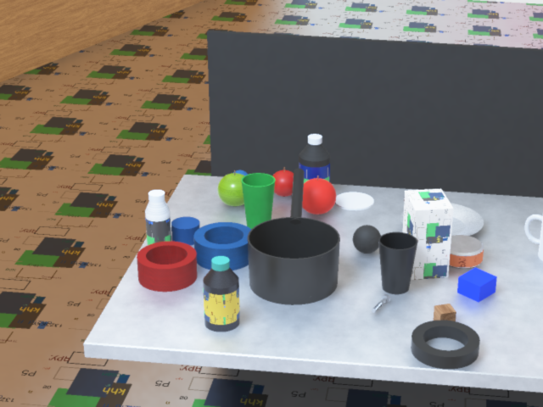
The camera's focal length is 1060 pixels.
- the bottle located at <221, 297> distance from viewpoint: 5.9 feet
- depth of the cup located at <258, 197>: 6.9 feet
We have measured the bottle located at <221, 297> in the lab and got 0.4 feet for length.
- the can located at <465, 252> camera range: 6.1 feet
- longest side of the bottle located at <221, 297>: 0.4 feet
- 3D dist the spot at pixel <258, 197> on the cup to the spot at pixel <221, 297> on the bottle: 1.1 feet
